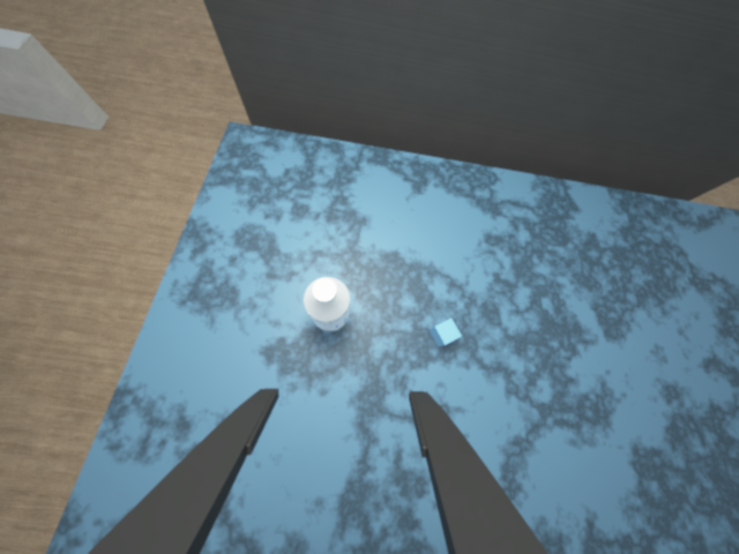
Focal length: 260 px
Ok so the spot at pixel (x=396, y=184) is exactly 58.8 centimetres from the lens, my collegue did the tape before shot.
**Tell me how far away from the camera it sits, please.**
58.8 centimetres

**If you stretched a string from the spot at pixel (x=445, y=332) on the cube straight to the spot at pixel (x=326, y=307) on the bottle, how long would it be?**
about 22 centimetres

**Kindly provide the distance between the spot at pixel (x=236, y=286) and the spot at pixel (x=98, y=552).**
about 44.6 centimetres

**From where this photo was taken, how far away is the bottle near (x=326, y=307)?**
about 35.2 centimetres

